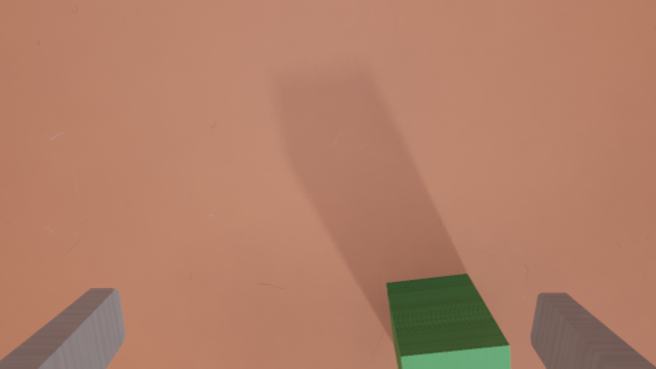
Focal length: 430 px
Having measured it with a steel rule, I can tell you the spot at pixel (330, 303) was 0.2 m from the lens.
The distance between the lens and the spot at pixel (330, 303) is 0.2 m.
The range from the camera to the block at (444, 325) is 0.16 m.
